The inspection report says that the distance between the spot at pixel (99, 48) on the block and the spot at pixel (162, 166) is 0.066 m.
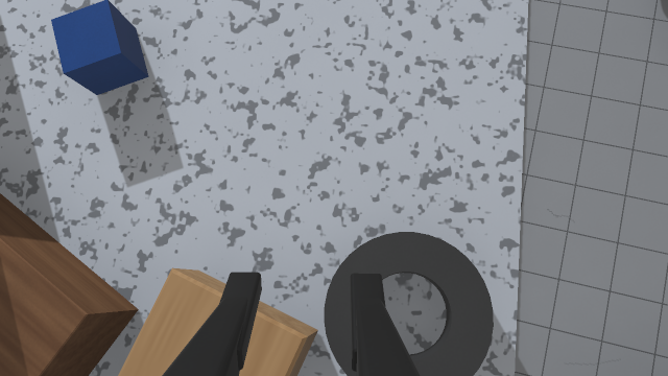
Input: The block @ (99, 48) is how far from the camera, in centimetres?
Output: 26.6 centimetres
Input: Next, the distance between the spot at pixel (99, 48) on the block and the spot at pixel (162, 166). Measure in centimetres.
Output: 6.6 centimetres
